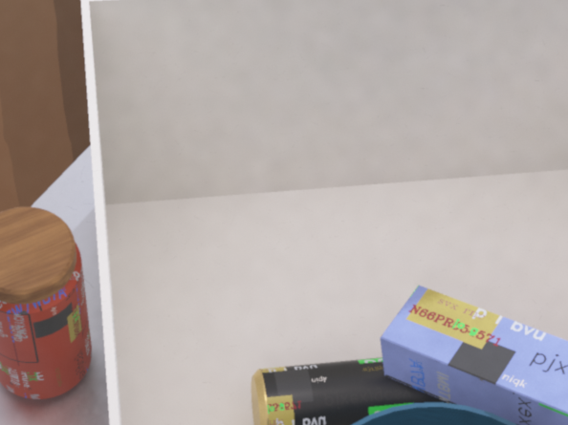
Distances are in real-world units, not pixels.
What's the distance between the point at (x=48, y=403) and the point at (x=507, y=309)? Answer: Approximately 329 mm.
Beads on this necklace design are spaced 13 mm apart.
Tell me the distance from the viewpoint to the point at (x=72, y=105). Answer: Approximately 1536 mm.
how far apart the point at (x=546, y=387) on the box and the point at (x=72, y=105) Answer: Approximately 915 mm.
